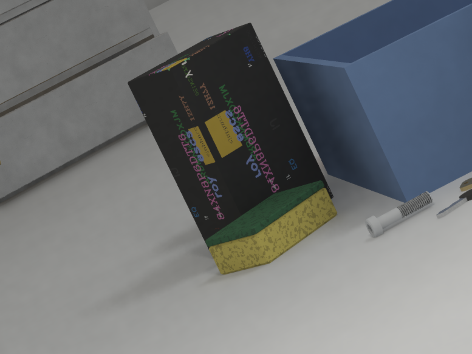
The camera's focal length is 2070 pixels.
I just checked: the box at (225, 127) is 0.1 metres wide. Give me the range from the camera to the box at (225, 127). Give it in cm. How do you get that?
True size = 10.0 cm (your figure)
Opposite edges: (168, 166), (291, 107)
Apparent size = sqrt((291 - 168)**2 + (166 - 107)**2) = 136 px
Distance from the camera = focal length * true size / apparent size = 2070 * 10.0 / 136 = 152.2 cm
